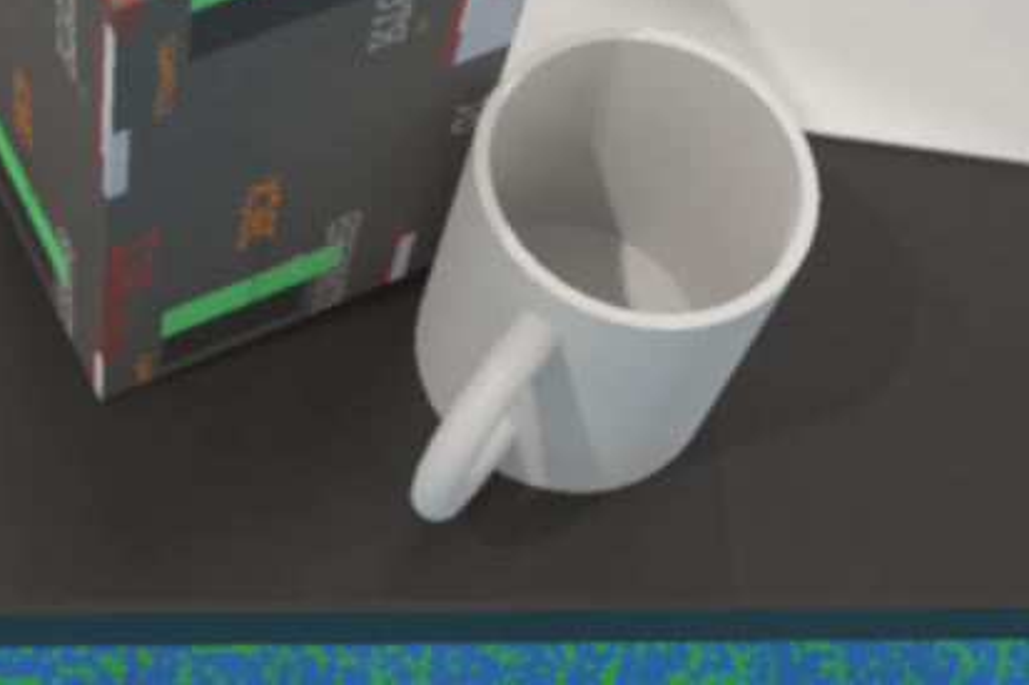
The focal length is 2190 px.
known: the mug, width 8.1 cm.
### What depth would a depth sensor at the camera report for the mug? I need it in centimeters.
62.5 cm

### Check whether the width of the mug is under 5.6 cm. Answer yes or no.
No

